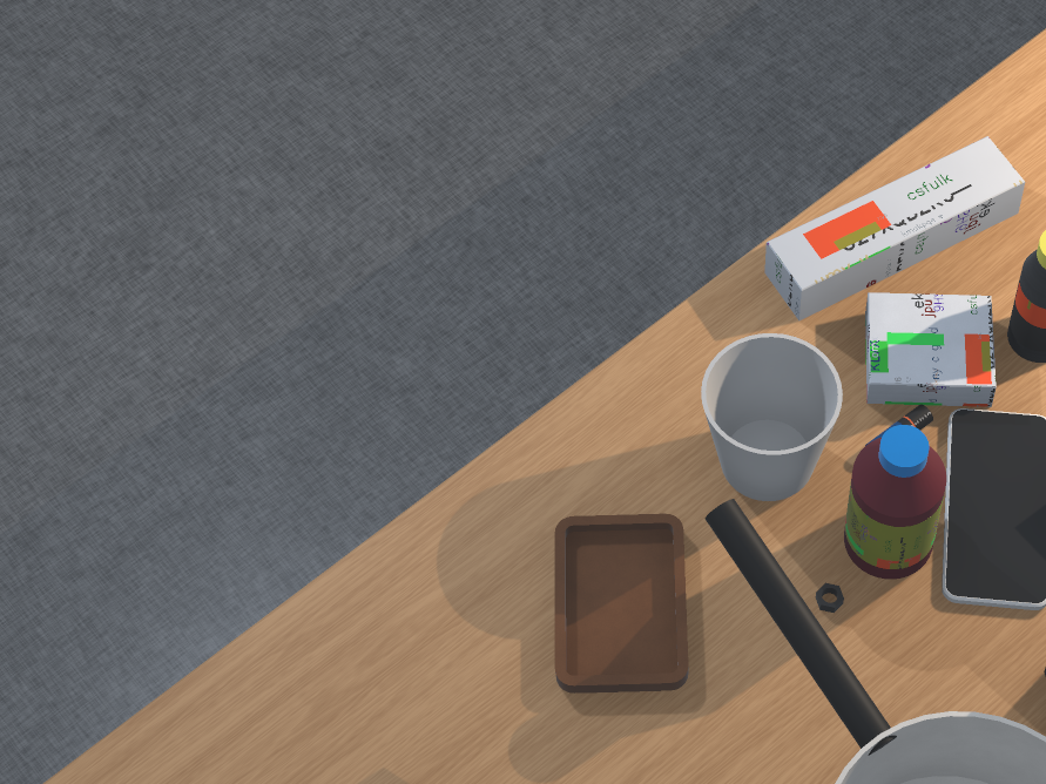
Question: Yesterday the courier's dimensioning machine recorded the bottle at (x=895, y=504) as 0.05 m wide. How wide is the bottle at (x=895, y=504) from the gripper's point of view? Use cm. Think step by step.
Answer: True size = 5.0 cm (as stated)
Answer: 5.0 cm
